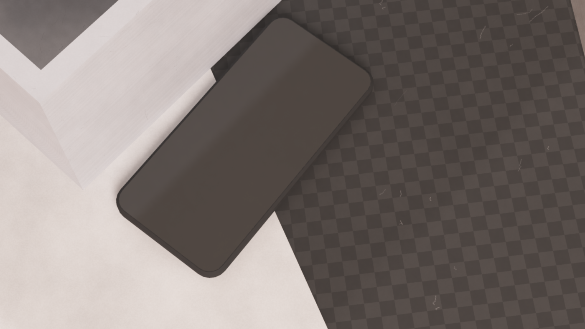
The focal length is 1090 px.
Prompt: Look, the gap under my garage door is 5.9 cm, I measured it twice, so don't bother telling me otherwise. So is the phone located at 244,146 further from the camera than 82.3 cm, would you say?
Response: no

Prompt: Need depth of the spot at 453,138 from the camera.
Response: 64.3 cm

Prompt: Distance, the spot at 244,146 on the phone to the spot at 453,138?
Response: 12.4 cm

